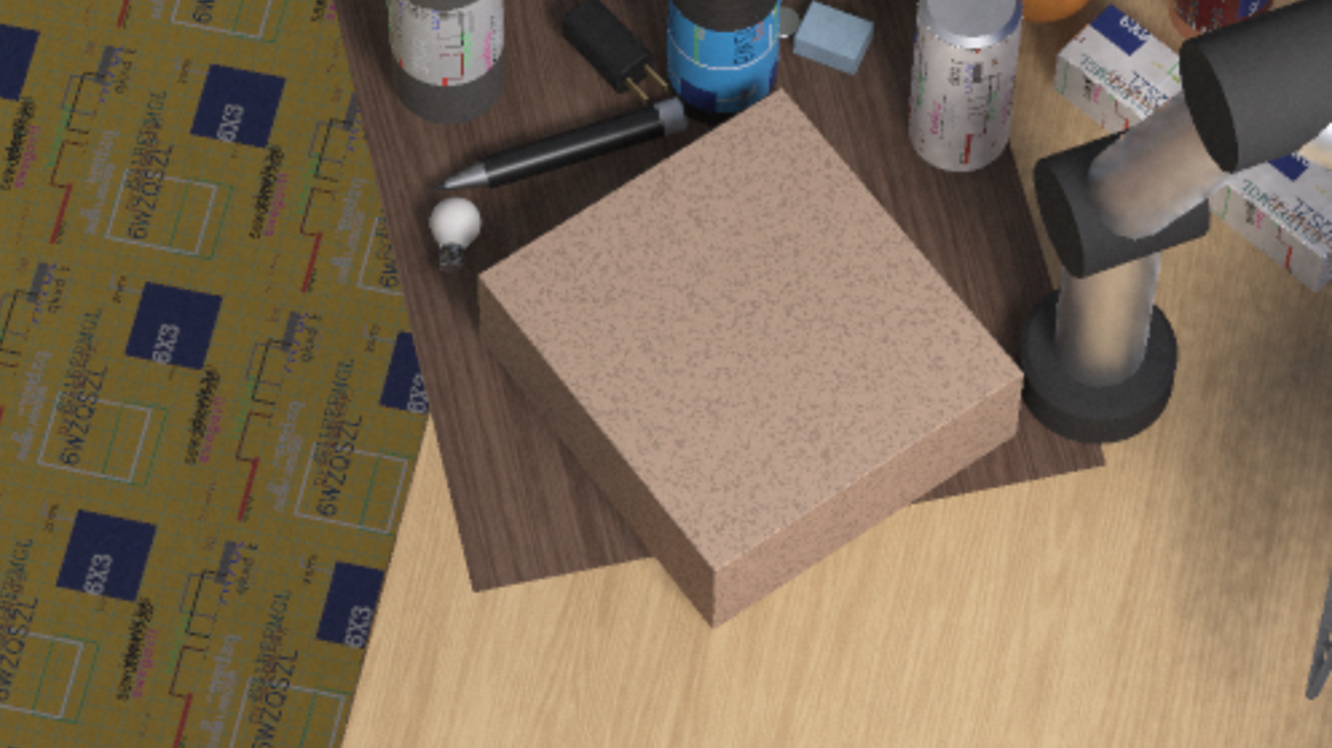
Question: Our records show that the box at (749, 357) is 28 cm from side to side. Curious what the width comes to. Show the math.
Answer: Actual size ≈ 28.0 cm (your figure)
So the width is 28.0 cm.
